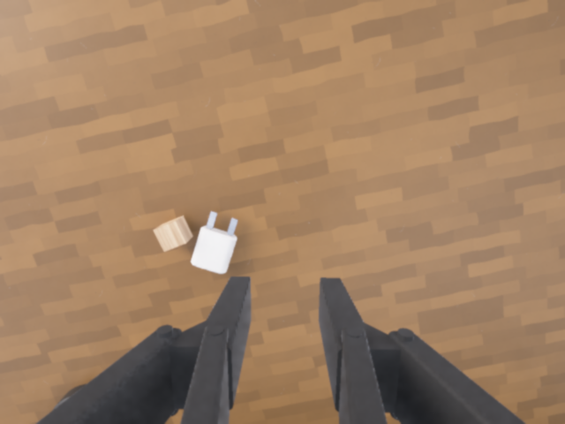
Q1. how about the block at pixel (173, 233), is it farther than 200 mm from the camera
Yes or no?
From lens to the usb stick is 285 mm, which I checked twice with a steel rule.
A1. Yes

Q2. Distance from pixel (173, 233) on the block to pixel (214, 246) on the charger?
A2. Approximately 42 mm

